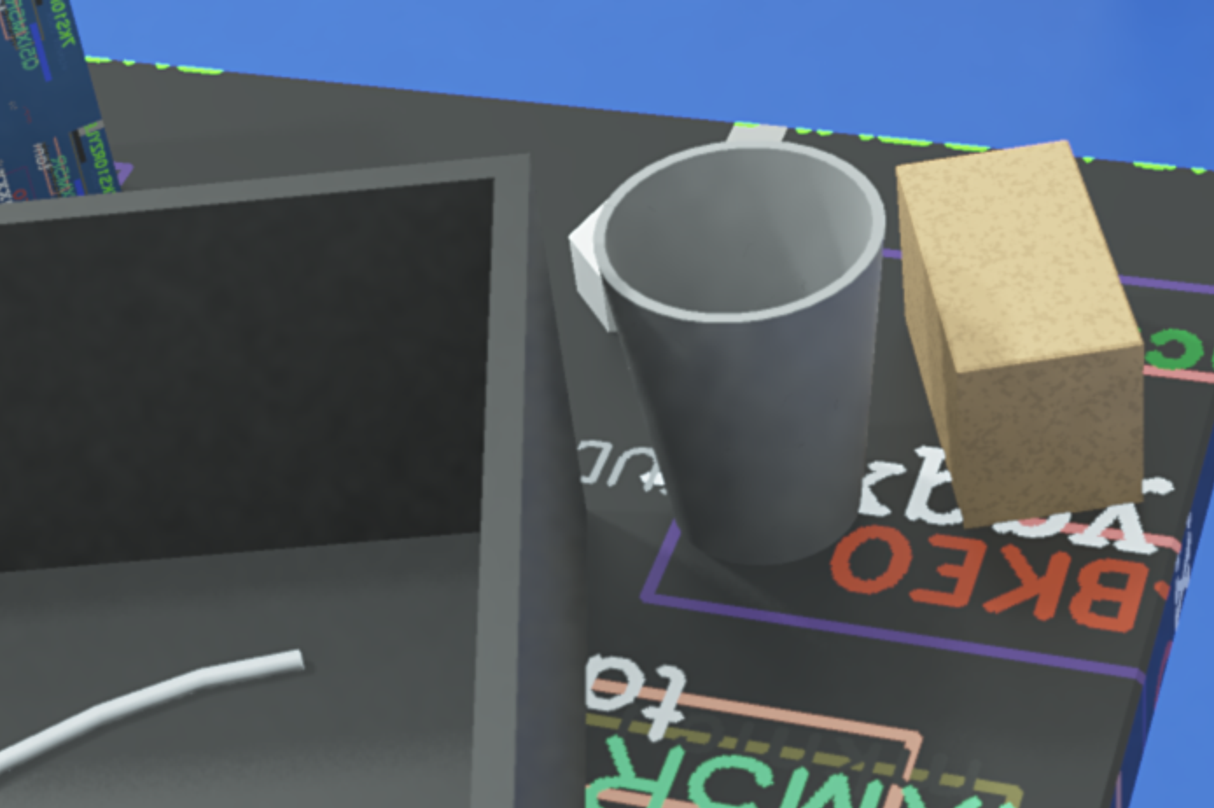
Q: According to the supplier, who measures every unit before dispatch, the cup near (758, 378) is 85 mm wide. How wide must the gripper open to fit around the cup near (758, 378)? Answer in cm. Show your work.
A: Real size: about 8.5 cm, as given
No estimate is needed, so the answer is 8.5 cm.
